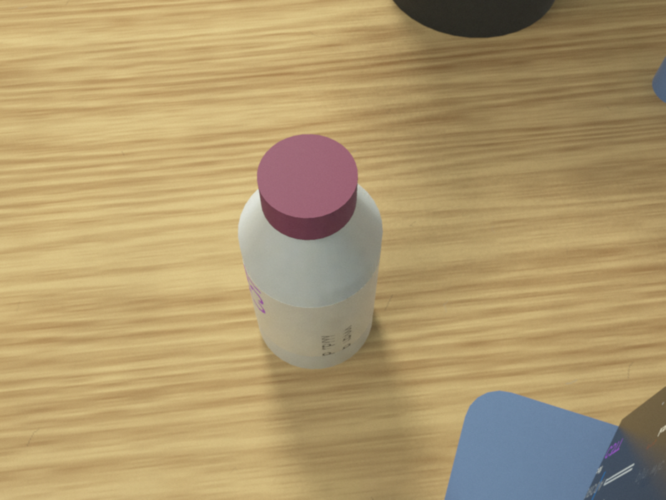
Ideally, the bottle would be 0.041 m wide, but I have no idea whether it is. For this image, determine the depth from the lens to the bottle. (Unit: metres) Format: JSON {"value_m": 0.22}
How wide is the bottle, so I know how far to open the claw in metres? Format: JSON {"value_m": 0.046}
